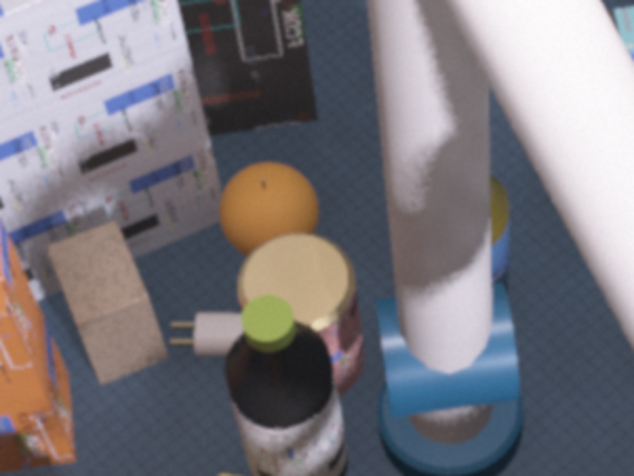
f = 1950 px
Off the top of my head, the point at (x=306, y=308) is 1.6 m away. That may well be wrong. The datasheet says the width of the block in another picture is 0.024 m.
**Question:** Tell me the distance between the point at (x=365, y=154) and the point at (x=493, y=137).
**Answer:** 0.09 m

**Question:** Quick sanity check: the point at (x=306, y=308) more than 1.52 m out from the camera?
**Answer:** no

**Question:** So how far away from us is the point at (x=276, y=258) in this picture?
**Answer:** 1.24 m

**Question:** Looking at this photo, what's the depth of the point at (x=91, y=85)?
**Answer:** 1.21 m

